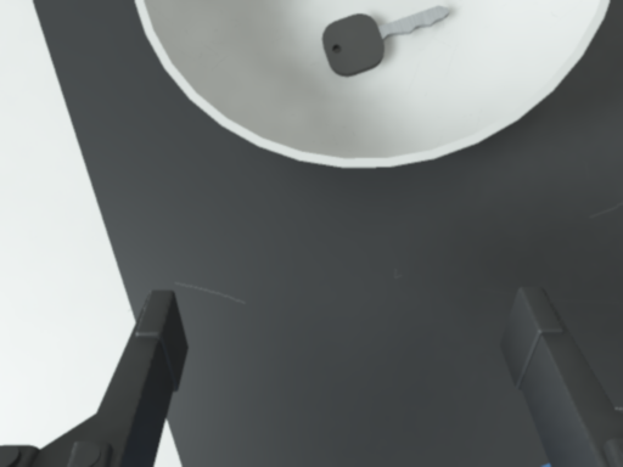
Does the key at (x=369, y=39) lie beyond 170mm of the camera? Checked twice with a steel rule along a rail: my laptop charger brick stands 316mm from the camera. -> yes
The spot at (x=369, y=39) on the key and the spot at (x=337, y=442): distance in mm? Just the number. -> 165
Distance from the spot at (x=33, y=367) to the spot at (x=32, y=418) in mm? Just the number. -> 21
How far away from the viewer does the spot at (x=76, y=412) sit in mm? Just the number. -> 214
